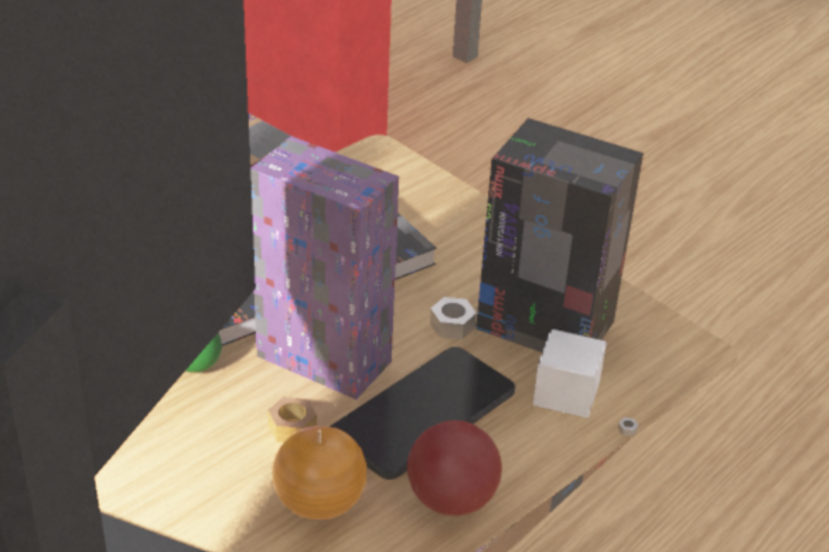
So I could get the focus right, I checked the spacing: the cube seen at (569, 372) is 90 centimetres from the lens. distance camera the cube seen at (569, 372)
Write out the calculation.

Distance ≈ 90.0 cm (from the question)
So the depth is 90.0 cm.
